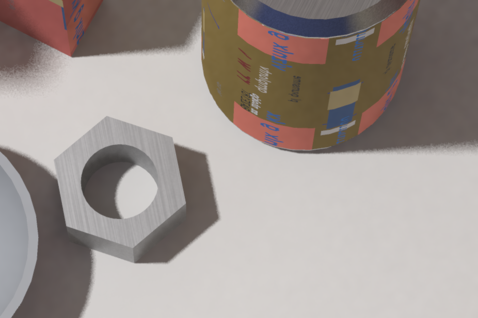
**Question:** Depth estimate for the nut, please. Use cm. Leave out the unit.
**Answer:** 81.9

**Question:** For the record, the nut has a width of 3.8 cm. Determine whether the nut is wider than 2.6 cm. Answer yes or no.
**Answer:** Yes

